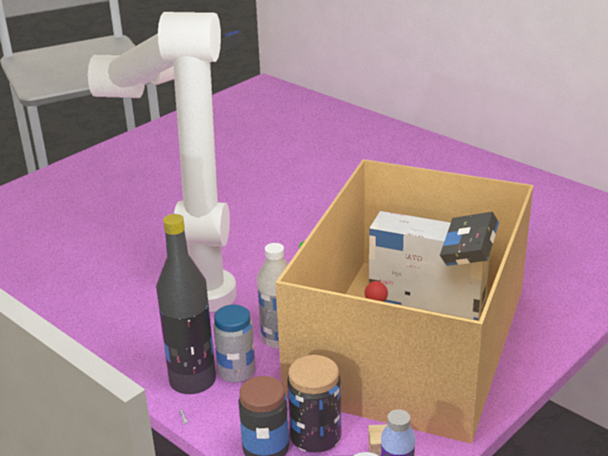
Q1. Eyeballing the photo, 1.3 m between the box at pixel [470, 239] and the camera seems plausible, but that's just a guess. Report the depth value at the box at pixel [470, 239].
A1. 1.5 m

